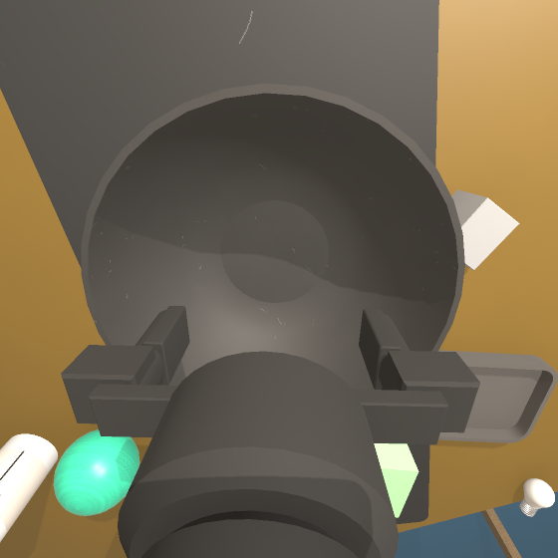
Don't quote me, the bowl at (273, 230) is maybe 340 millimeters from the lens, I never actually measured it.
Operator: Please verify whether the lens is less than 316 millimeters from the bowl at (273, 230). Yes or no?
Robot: yes
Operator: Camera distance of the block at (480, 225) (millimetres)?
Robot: The camera is 173 millimeters from the block at (480, 225).
